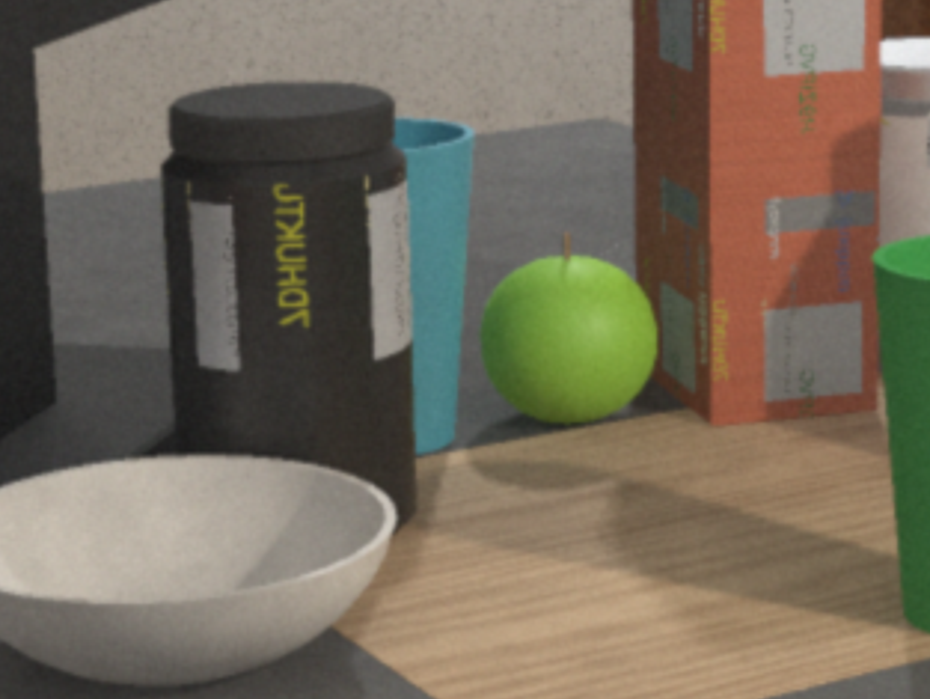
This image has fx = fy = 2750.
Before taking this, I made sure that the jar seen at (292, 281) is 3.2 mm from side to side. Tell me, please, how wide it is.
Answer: Roughly 75 mm. The 3.2 mm figure must have the wrong number or unit.
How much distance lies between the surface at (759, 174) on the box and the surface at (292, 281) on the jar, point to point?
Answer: 215 mm
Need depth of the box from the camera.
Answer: 988 mm
